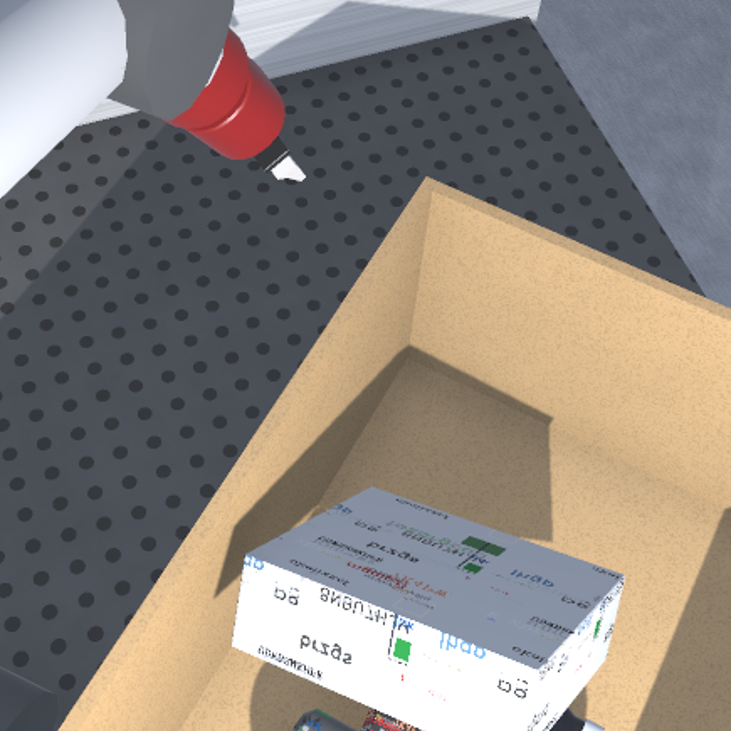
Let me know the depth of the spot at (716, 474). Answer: 927 mm
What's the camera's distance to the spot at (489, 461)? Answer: 969 mm
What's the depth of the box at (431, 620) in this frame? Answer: 671 mm
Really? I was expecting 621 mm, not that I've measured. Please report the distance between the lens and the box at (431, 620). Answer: 671 mm
